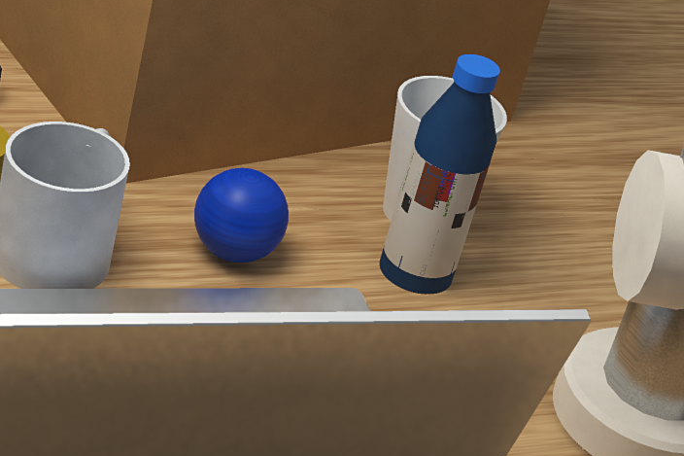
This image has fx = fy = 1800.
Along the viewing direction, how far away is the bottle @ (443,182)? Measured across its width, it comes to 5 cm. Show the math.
Real span ≈ 5.0 cm (from the question)
Edge pixels: (408, 162), (482, 184)
Apparent span = √((482 − 408)² + (184 − 162)²) = 77 px
Depth = focal length × real span / apparent span = 1800 × 5.0 / 77 = 116.9 cm
